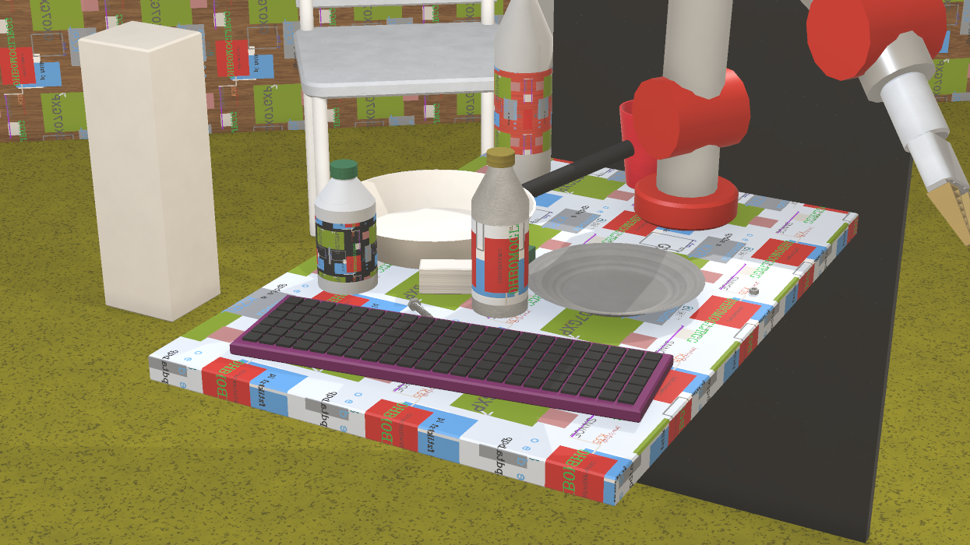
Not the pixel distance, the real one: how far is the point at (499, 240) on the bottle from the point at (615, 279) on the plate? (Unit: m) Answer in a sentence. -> Between the point at (499, 240) on the bottle and the point at (615, 279) on the plate, the distance is 0.19 m.
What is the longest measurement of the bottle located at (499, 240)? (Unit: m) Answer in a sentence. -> The span of the bottle located at (499, 240) along its longest direction is 0.19 m.
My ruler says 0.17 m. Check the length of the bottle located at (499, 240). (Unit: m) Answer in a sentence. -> Along its longest axis, the bottle located at (499, 240) measures 0.17 m.
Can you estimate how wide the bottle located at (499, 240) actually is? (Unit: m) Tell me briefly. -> The bottle located at (499, 240) measures 0.06 m across.
